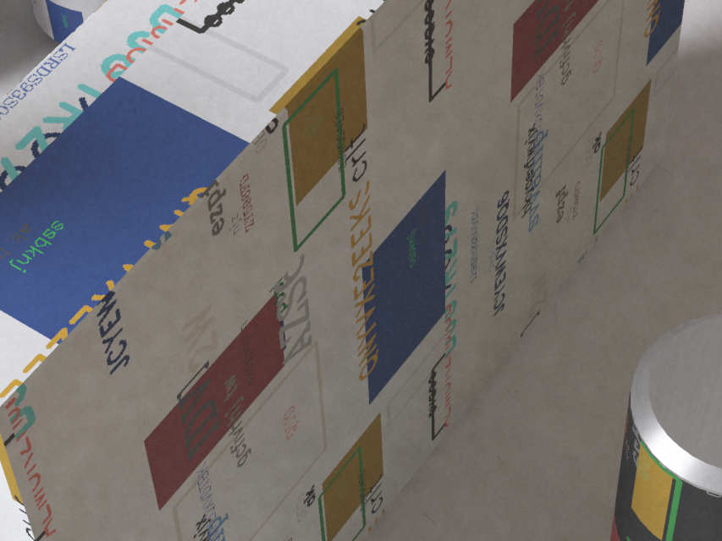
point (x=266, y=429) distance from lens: 49.9 cm
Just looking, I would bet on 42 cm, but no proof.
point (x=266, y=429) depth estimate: 49.9 cm
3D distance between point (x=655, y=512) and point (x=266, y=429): 9.9 cm
